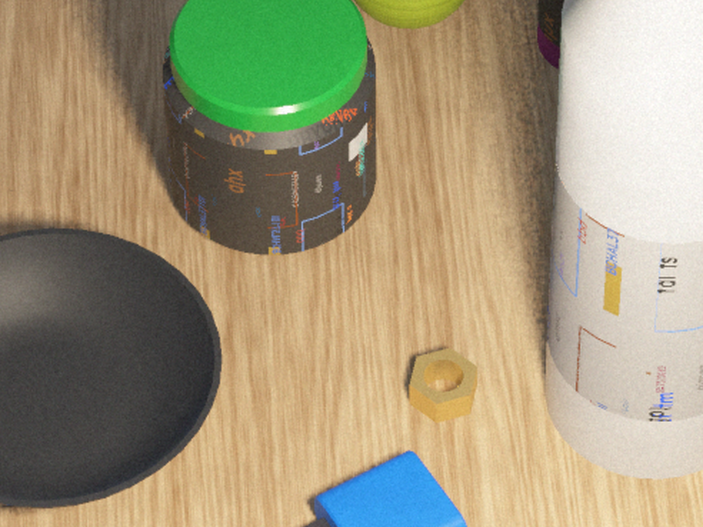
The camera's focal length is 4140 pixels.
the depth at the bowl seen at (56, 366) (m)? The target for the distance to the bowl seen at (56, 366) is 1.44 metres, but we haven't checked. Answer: 1.73
